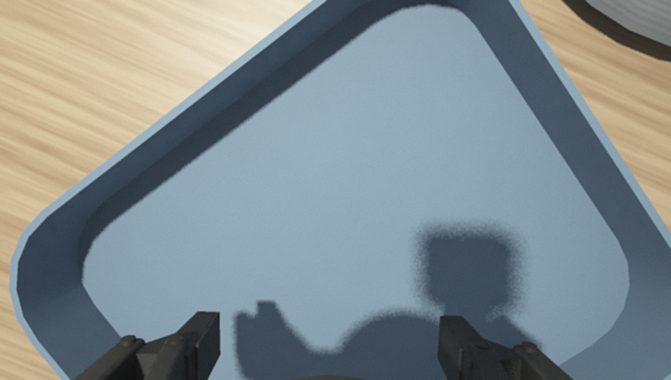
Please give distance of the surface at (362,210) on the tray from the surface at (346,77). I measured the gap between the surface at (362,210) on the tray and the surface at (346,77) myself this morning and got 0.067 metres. 0.067 metres
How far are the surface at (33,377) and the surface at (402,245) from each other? 0.221 metres
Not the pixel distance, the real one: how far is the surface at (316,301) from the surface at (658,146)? 0.189 metres
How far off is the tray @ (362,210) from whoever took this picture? 0.212 metres
